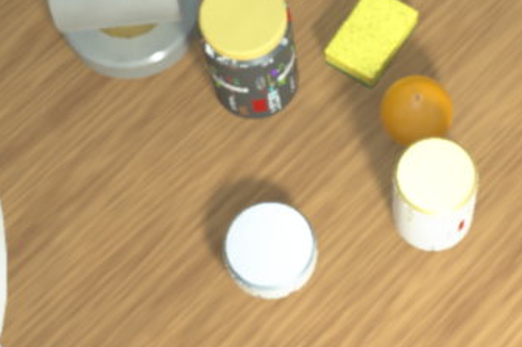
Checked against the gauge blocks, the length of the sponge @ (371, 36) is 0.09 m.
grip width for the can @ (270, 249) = 0.08 m
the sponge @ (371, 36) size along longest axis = 0.09 m
